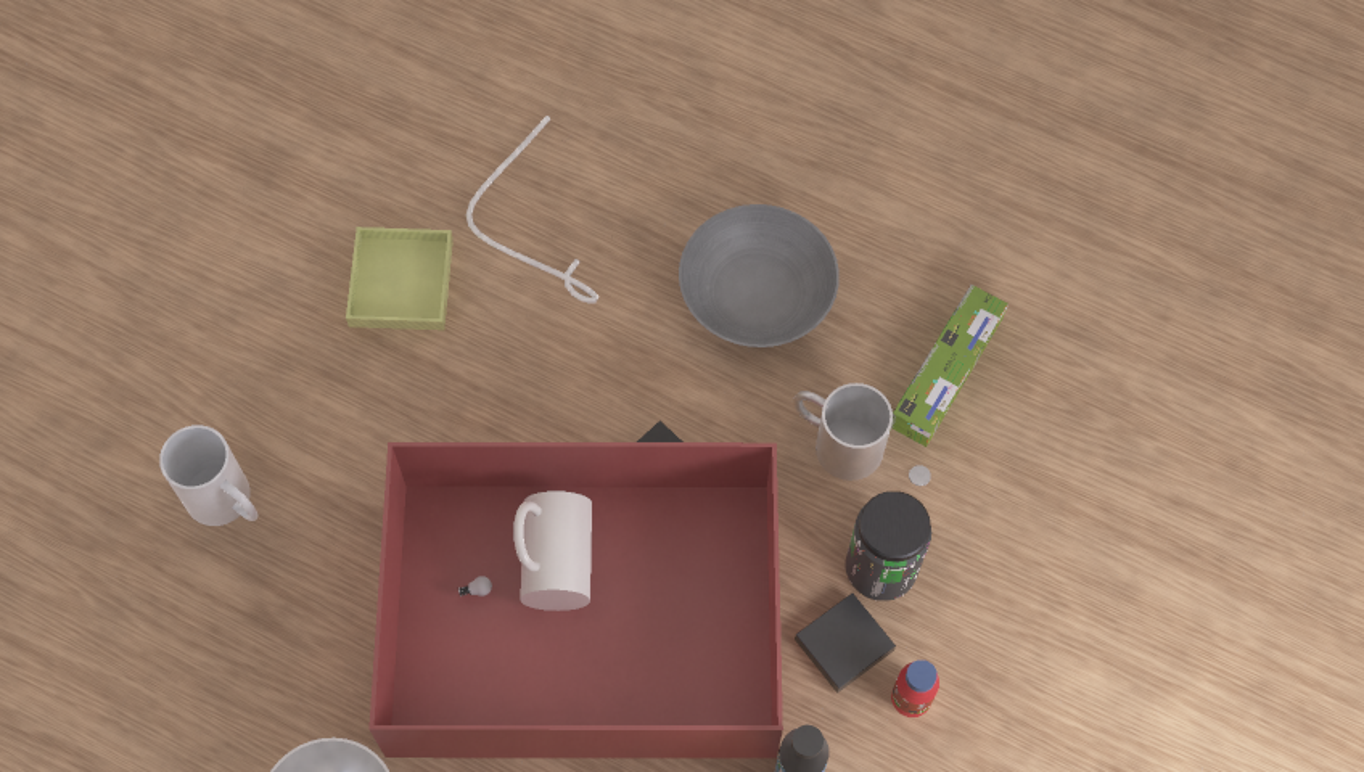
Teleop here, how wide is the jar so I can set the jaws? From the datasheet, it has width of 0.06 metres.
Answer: 0.06 metres
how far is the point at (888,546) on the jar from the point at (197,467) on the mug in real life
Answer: 0.59 metres
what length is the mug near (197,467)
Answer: 0.09 metres
